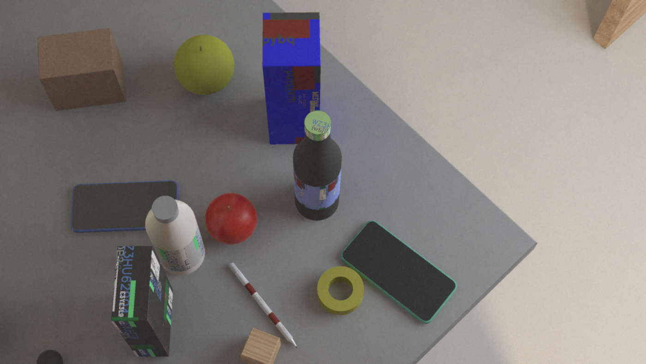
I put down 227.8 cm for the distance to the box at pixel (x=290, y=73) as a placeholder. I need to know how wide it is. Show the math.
Distance from the camera: about 115.5 cm
Edge pixels: (263, 78), (320, 78)
Apparent size = 320 - 263 = 57 px
Focal length: about 950 px
Physical size = distance from the camera * apparent size / focal length = 115.5 * 57 / 950 = 6.9 cm
